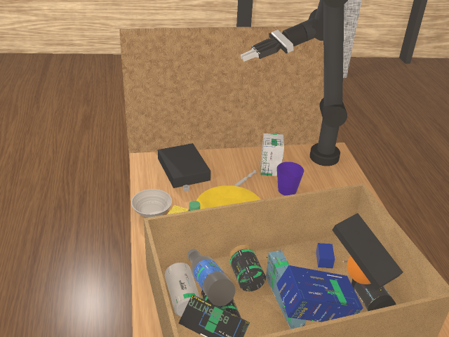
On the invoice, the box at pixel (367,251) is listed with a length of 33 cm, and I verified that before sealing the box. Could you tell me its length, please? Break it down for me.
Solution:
Actual size = 33.0 cm, as given
No estimate is needed, so the answer is 33.0 cm.
